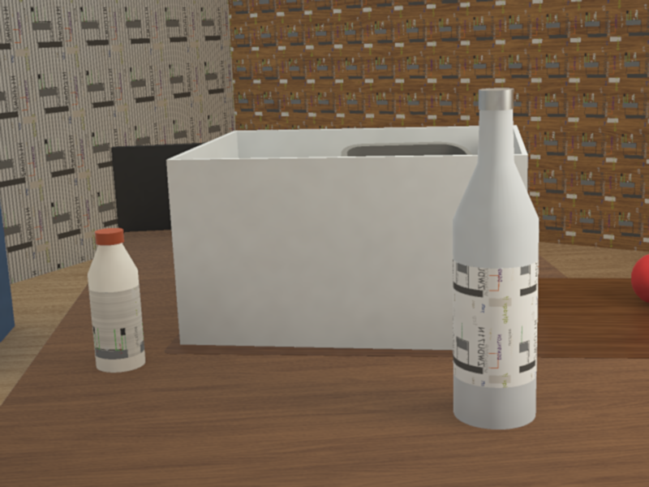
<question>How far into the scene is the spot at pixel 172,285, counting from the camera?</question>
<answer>135.4cm</answer>
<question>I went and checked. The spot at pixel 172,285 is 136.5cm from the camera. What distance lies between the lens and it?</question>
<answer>136.5cm</answer>
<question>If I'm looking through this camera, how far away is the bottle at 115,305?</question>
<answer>100cm</answer>
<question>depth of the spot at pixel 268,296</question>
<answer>106.8cm</answer>
